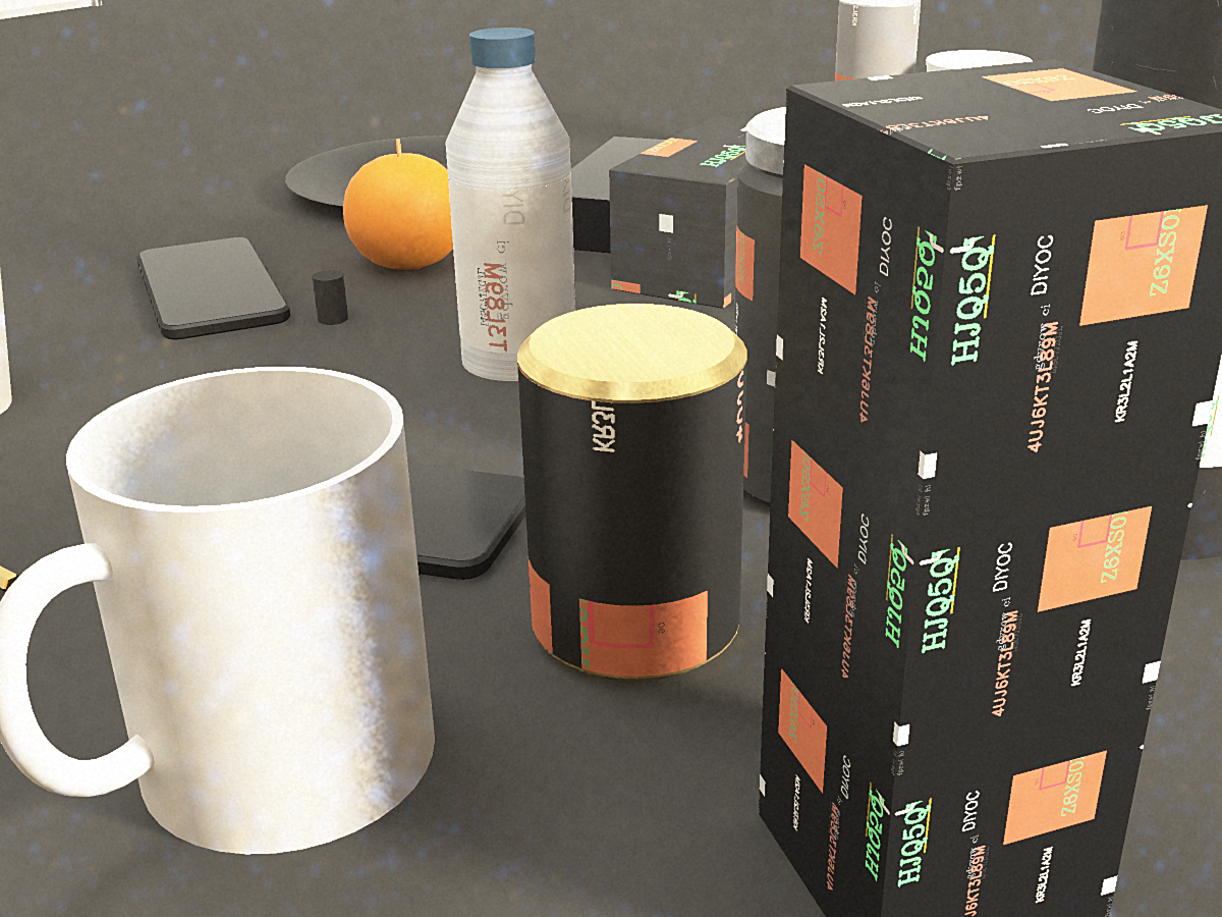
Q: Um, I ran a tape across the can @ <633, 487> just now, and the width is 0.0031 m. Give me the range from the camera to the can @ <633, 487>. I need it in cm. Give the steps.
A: 0.0031 m can't be right, so I'll go by the picture.
Actual span ≈ 7.1 cm
Endpoints: (524, 492), (742, 492)
Span in pixels = 742 - 524 = 218 px
Focal length ≈ 1370 px
Distance = focal length * actual span / span in pixels = 1370 * 7.1 / 218 = 44.6 cm
